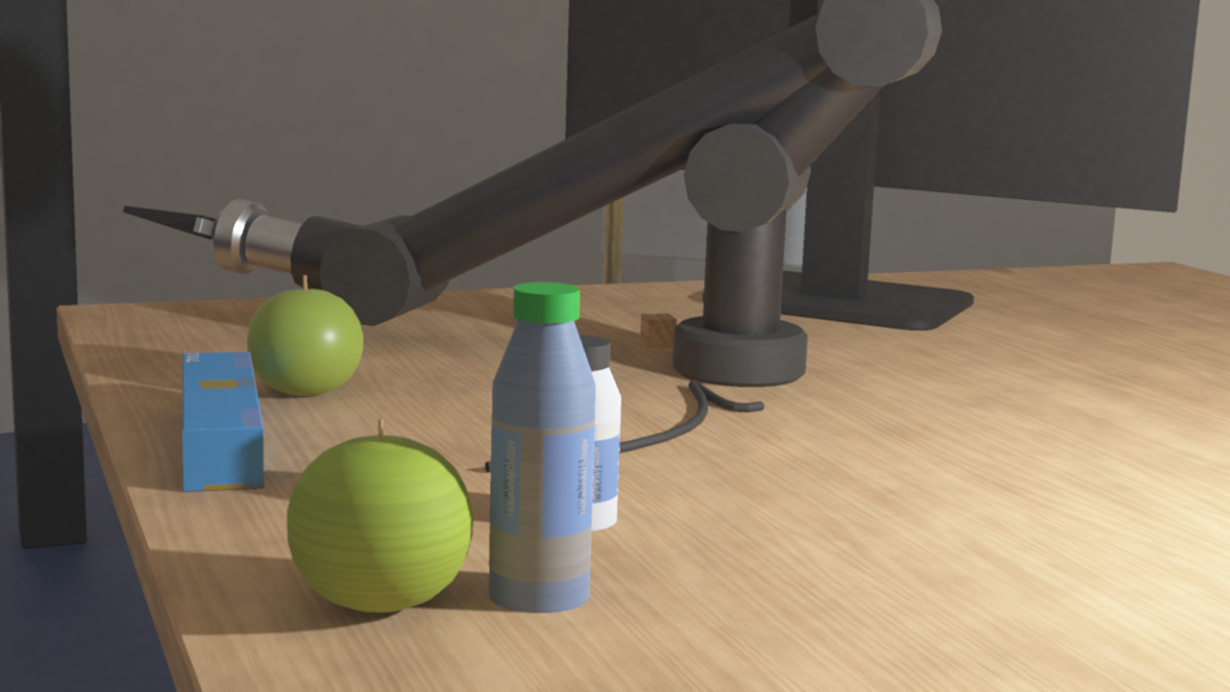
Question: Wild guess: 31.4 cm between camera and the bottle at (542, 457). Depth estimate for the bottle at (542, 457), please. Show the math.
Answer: Actual size: about 15.1 cm
Opposite edges: (538, 612), (546, 283)
Apparent size = sqrt((546 - 538)^2 + (612 - 283)^2) = 329 px
Focal length: about 1650 px
Distance from the camera = focal length * actual size / apparent size = 1650 * 15.1 / 329 = 75.7 cm
